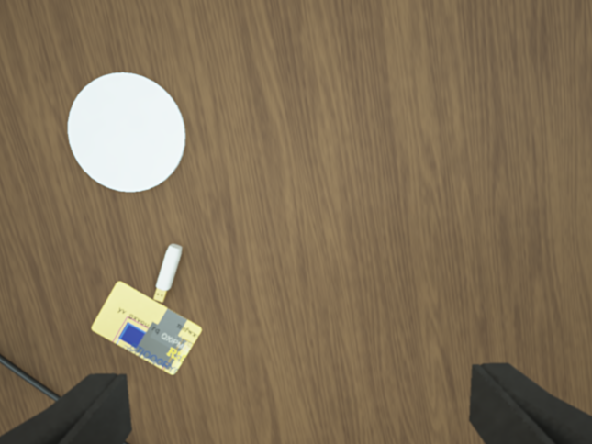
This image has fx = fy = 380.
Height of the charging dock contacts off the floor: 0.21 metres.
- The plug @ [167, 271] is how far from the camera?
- 0.328 metres
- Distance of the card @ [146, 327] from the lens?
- 0.349 metres
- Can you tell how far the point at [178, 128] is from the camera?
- 0.321 metres
